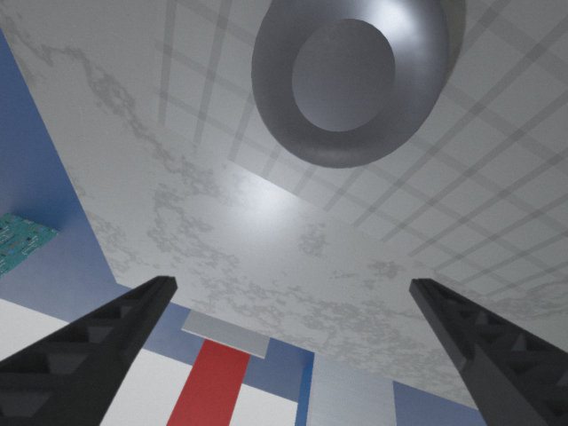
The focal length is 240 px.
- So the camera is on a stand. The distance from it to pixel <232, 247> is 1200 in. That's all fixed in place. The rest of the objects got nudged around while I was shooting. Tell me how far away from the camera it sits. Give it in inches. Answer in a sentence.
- About 17.5 in, going by the photo. Is 1200 in a typo?
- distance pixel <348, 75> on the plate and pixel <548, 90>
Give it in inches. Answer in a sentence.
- It's about 6.5 in.
